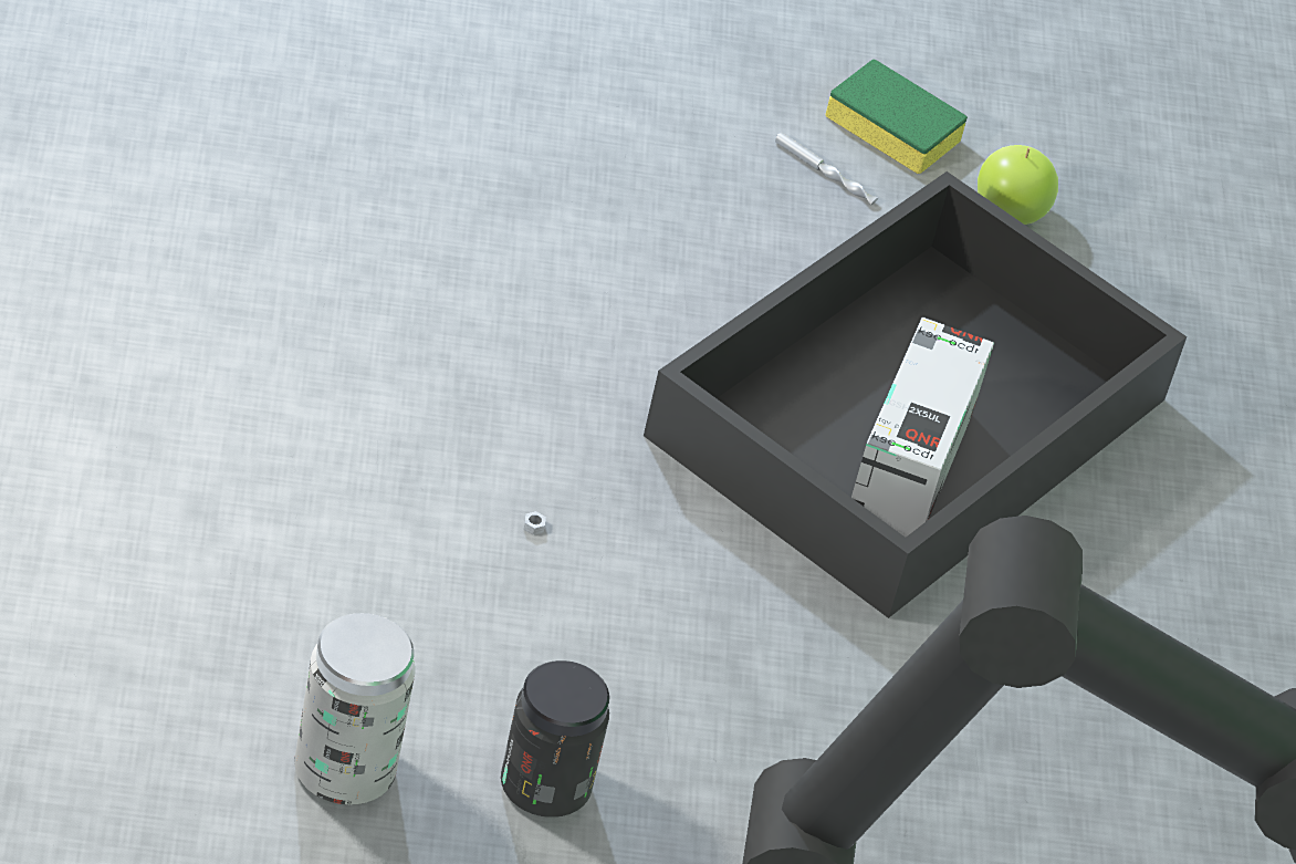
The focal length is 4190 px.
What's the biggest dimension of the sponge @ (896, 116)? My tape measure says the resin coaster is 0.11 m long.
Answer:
0.11 m
